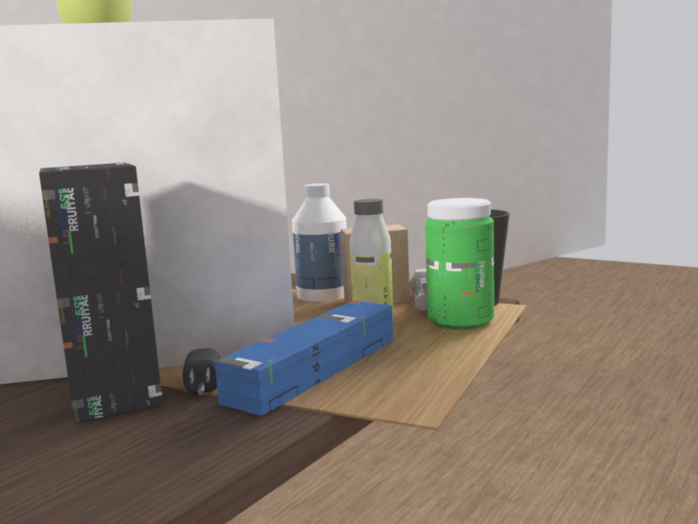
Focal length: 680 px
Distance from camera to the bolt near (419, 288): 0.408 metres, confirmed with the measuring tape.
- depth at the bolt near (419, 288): 0.408 metres.
